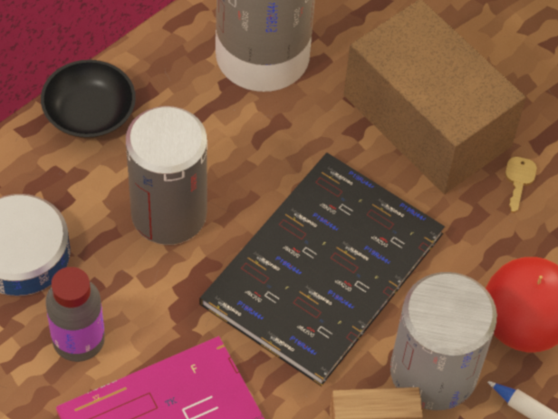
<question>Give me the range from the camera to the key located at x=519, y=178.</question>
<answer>1.48 m</answer>
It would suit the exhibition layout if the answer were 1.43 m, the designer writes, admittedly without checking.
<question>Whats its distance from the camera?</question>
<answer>1.48 m</answer>
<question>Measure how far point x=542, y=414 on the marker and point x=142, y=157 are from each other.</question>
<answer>0.39 m</answer>
